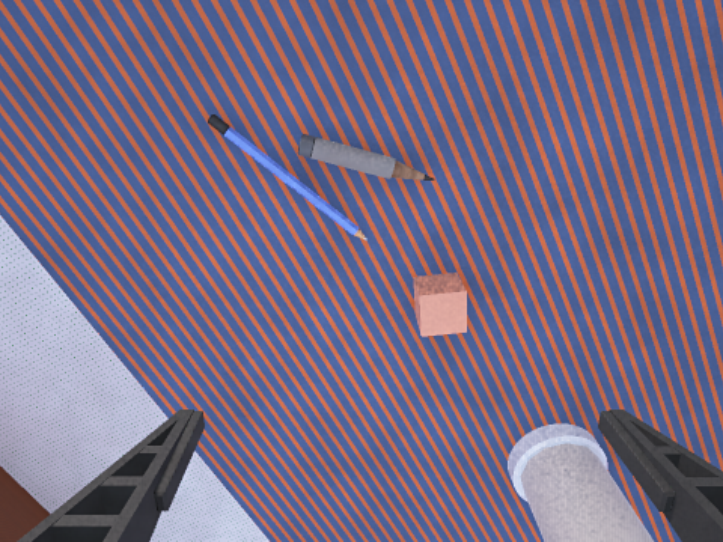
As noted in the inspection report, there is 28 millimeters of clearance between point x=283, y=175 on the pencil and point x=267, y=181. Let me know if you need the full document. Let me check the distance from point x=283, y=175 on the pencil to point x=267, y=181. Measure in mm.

28

